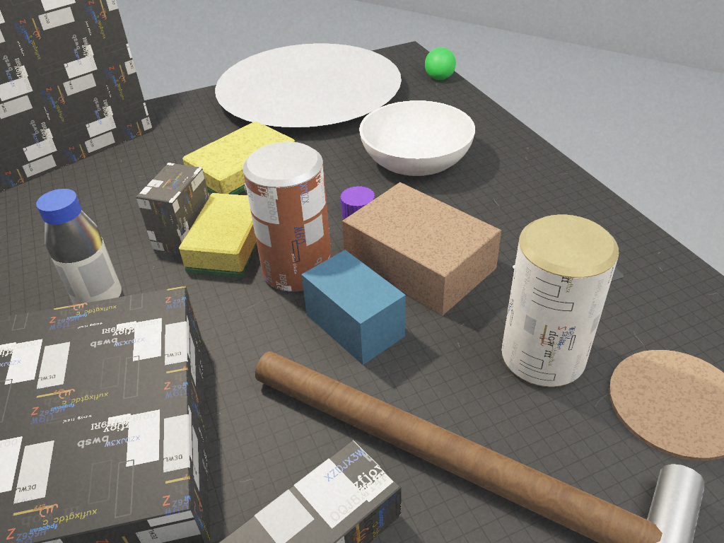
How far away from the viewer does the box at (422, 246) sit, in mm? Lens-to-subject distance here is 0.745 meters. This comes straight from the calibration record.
745 mm

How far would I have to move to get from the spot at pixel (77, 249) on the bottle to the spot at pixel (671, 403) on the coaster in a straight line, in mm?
631 mm

